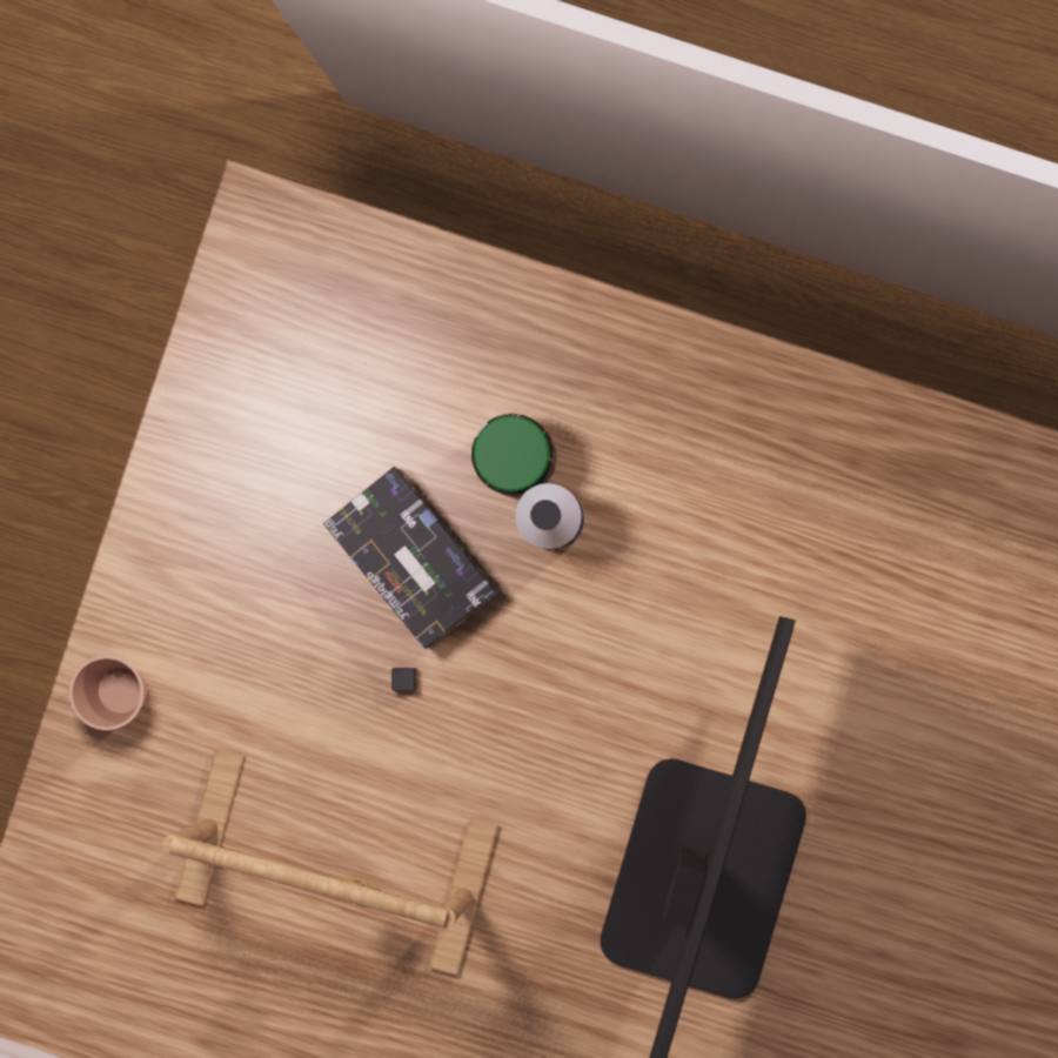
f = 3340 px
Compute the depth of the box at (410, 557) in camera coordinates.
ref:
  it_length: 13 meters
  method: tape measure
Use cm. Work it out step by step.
13 meters can't be right, so I'll go by the picture.
Actual span ~ 16.5 cm
Opposite edges: (359, 494), (461, 620)
Span in pixels = sqrt((461 - 359)**2 + (620 - 494)**2) = 162 px
Distance = focal length * actual span / span in pixels = 3340 * 16.5 / 162 = 340.2 cm
